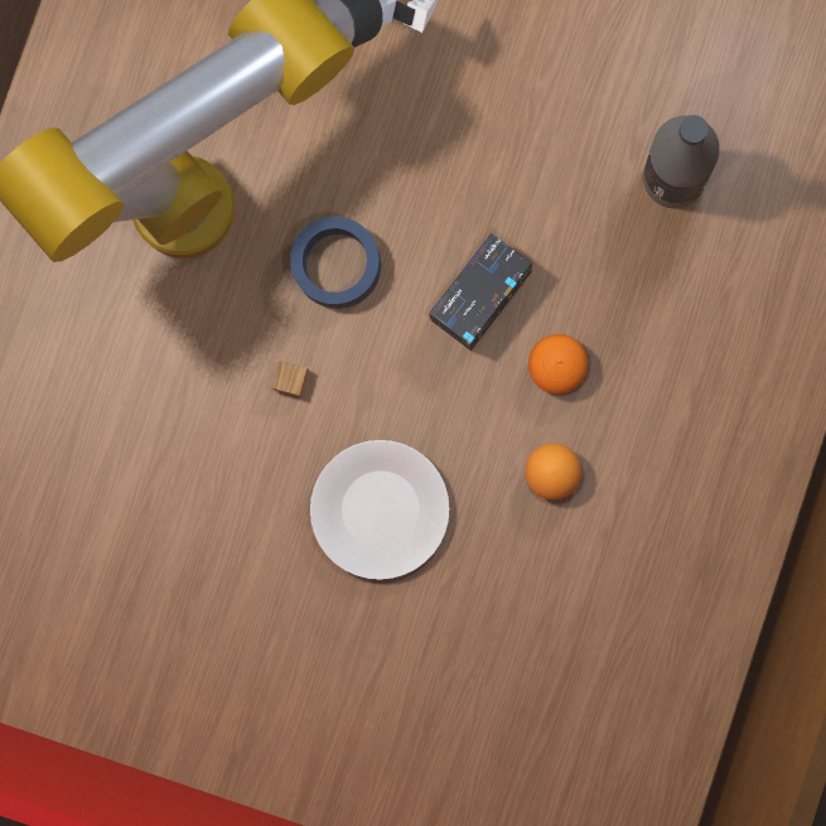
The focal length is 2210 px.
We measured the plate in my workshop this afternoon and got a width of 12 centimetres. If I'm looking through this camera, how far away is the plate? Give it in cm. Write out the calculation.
Actual span ≈ 12.0 cm, as given
Endpoints: (310, 509), (448, 509)
Apparent span = 448 − 310 = 138 px
Depth = focal length × actual span / apparent span = 2210 × 12.0 / 138 = 192.2 cm
